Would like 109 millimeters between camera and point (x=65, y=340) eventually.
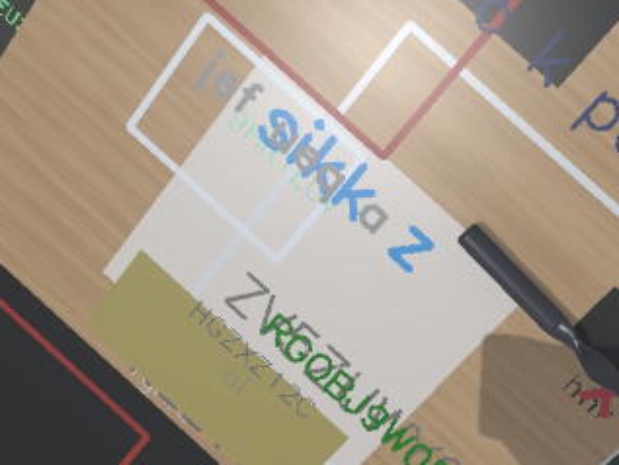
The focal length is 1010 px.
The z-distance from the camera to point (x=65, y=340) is 254 millimeters.
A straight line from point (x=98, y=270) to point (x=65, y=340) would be 22 millimeters long.
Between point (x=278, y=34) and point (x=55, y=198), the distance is 70 millimeters.
